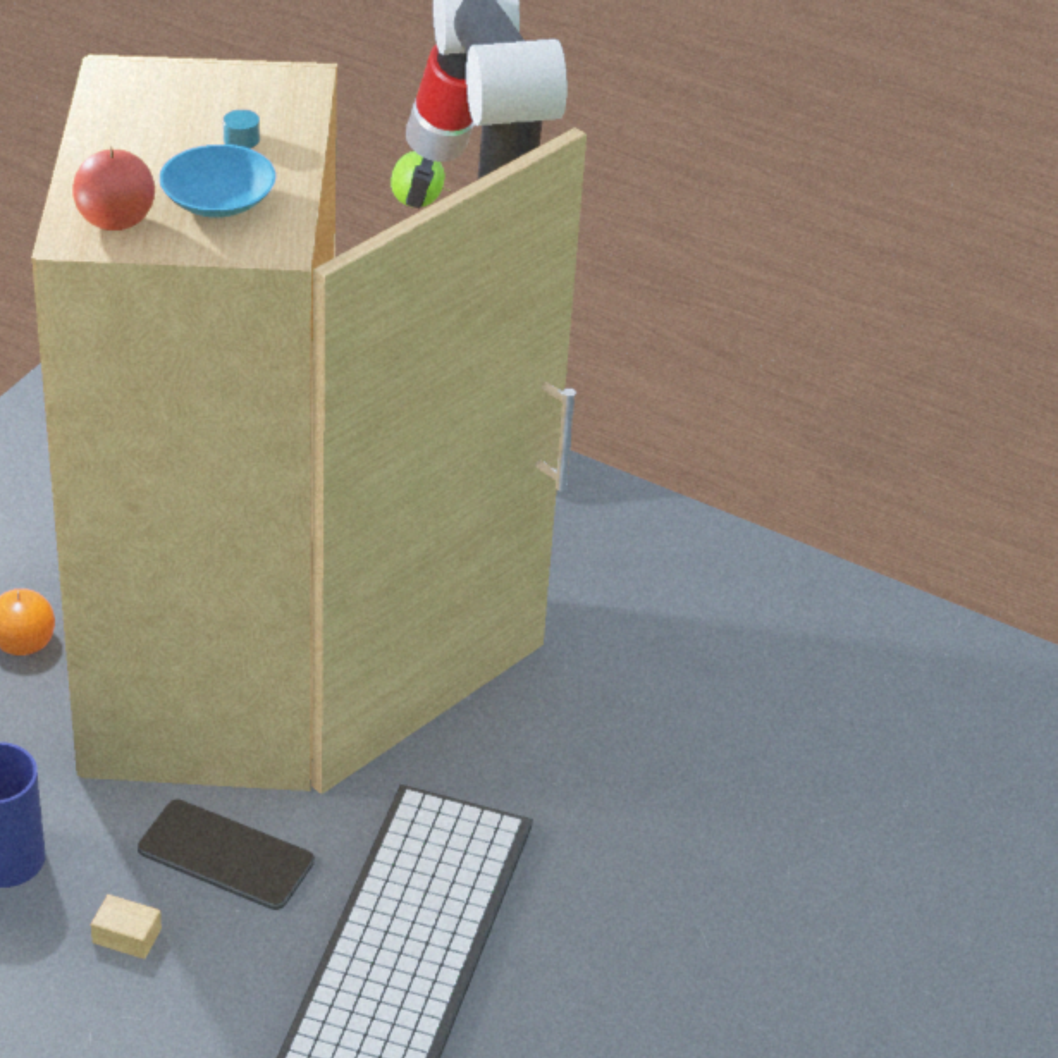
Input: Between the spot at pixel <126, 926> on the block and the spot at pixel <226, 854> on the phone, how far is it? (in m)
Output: 0.14 m.
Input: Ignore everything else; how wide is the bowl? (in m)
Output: 0.09 m.
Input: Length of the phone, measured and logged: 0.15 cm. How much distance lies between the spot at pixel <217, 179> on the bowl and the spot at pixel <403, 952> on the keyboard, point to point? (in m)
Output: 0.7 m.
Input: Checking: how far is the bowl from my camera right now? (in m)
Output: 2.16 m.
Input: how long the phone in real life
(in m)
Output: Roughly 0.15 m. The 0.15 cm figure must have the wrong number or unit.
